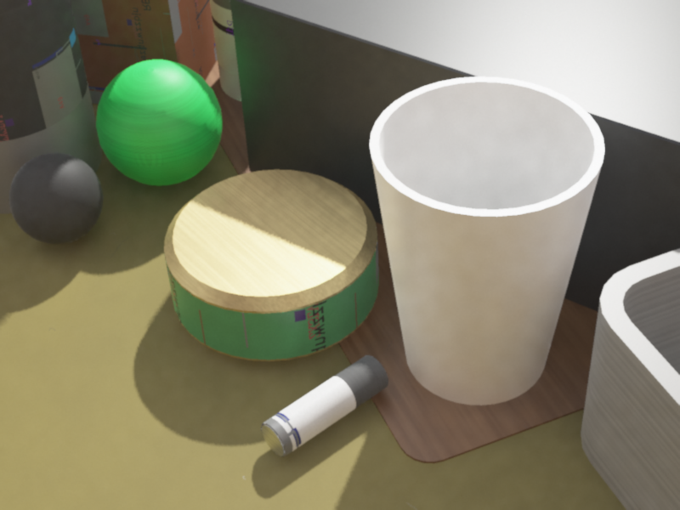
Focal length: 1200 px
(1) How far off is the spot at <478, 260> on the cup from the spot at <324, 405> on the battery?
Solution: Just about 86 mm.
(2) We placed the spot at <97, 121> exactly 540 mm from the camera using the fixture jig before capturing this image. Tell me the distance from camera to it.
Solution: No need to estimate: it's 540 mm.
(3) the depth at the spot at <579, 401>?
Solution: The camera is 451 mm from the spot at <579, 401>.
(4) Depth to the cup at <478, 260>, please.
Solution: It's 391 mm away.
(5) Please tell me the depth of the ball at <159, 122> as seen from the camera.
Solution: Depth: 521 mm.
